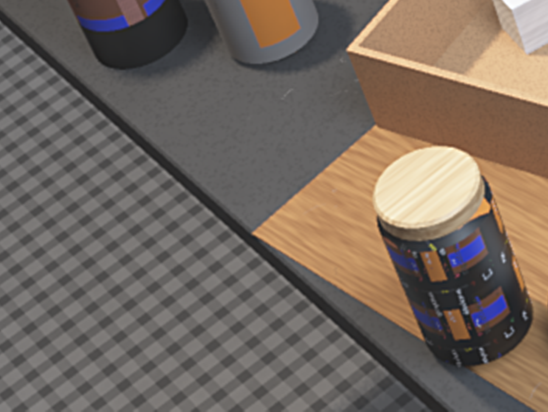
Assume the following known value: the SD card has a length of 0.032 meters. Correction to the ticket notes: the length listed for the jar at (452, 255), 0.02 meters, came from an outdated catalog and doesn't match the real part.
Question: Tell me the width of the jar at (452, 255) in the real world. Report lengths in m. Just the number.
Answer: 0.07

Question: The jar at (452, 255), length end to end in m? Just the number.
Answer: 0.14

